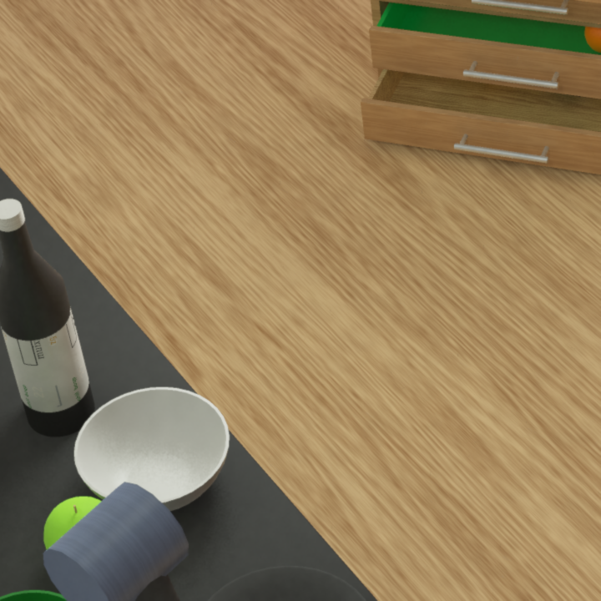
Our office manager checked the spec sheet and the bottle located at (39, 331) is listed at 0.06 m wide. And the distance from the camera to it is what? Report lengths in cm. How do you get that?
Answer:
Real span ≈ 6.0 cm (from the question)
Edge pixels: (1, 327), (70, 307)
Span in pixels = sqrt((70 - 1)^2 + (327 - 307)^2) = 72 px
Focal length ≈ 2200 px
Depth = focal length * real span / span in pixels = 2200 * 6.0 / 72 = 183.3 cm
